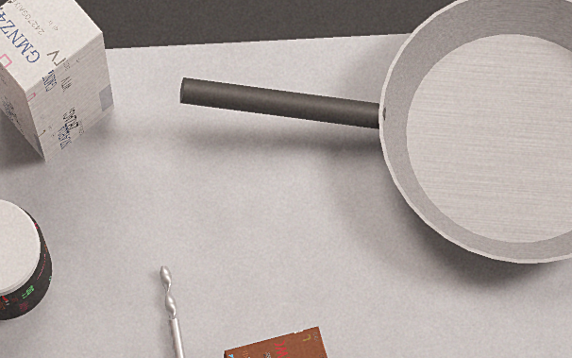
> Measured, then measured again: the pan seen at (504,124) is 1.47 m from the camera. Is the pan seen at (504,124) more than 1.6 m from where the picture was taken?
no
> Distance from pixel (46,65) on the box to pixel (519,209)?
0.39 m
